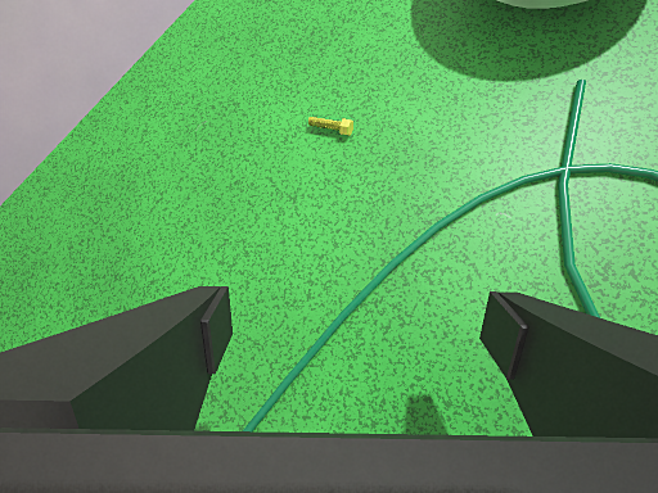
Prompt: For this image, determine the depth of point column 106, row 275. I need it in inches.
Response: 8.1

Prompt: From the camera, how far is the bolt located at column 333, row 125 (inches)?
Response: 7.3

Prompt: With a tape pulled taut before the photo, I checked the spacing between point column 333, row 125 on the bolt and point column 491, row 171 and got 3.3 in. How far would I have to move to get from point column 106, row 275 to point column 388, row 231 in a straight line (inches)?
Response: 6.6

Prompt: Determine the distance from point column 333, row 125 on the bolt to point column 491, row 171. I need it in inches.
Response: 3.3

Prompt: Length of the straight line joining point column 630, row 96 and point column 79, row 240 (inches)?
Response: 12.1

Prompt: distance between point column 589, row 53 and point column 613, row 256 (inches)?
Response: 4

